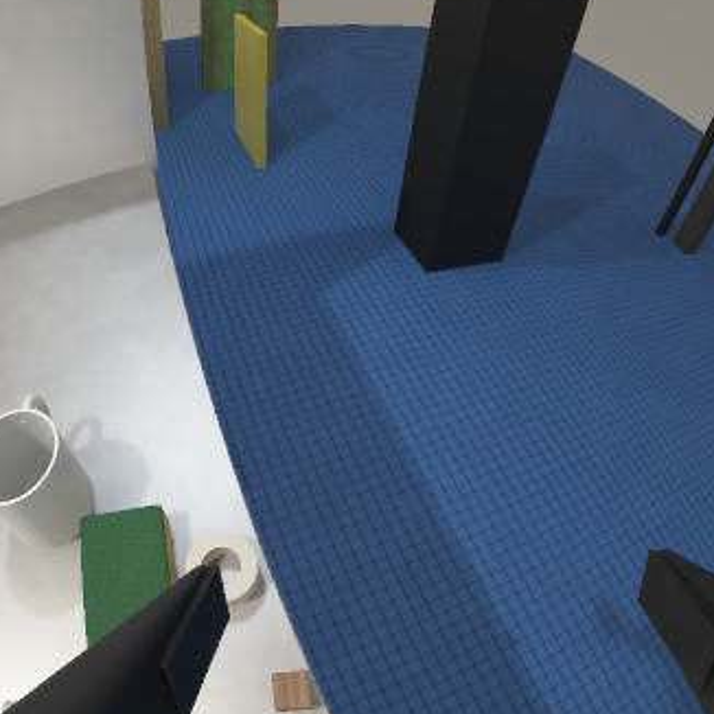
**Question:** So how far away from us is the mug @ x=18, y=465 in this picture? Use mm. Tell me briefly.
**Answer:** The depth is 397 mm.

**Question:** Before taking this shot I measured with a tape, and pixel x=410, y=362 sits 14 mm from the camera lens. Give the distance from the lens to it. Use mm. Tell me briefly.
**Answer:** About 1362 mm, going by the photo. Is 14 mm a typo?

